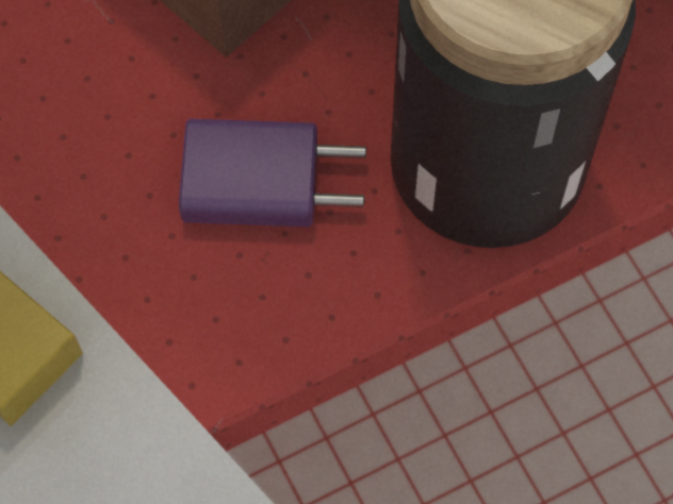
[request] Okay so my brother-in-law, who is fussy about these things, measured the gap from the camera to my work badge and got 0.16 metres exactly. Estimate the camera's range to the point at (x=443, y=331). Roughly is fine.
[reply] 0.56 metres
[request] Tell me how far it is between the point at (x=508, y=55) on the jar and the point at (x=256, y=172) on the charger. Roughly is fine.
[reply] 0.14 metres
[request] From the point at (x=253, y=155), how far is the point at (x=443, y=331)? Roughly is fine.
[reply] 0.09 metres
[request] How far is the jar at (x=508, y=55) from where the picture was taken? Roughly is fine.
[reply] 0.44 metres
